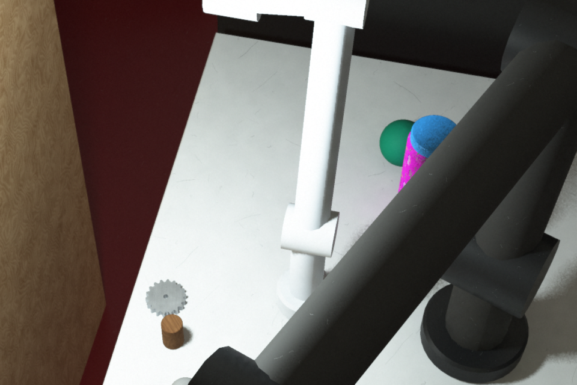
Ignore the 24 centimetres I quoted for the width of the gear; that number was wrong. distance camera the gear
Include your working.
Actual size: about 5.1 cm
Edges: (146, 302), (185, 293)
Size in pixels = sqrt((185 - 146)^2 + (302 - 293)^2) = 40 px
Focal length: about 1210 px
Distance from the camera = focal length * actual size / size in pixels = 1210 * 5.1 / 40 = 154.3 cm
